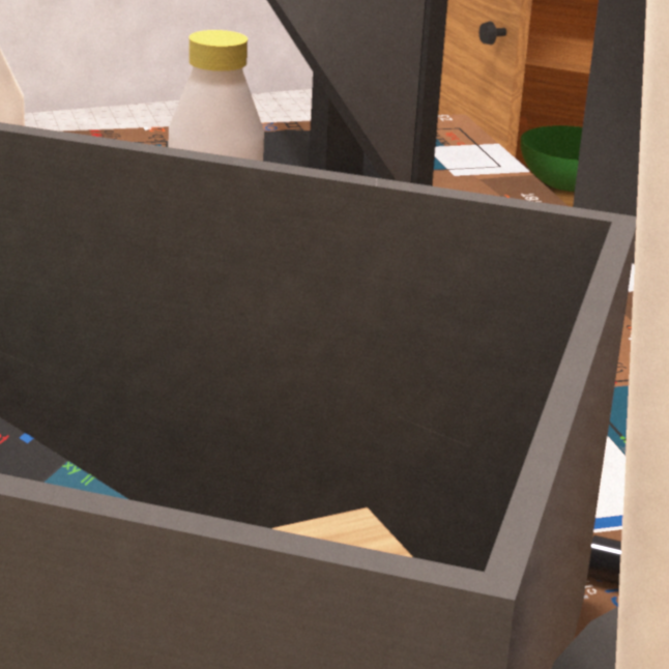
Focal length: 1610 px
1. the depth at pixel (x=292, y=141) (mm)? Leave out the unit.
1146
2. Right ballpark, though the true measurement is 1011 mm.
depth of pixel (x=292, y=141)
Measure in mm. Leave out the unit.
1011
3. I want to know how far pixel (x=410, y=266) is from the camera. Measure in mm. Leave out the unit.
551
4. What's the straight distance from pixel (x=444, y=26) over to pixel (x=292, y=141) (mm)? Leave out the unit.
359
